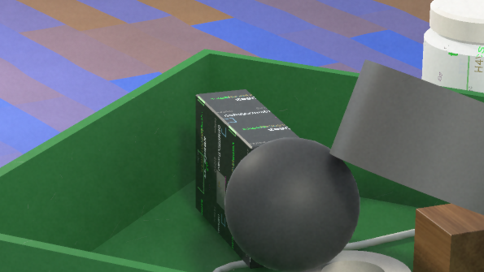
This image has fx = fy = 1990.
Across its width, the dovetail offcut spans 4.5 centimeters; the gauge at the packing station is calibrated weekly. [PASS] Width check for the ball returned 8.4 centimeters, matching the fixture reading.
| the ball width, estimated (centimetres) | 8.4 |
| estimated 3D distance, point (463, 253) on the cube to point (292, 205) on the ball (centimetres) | 13.6 |
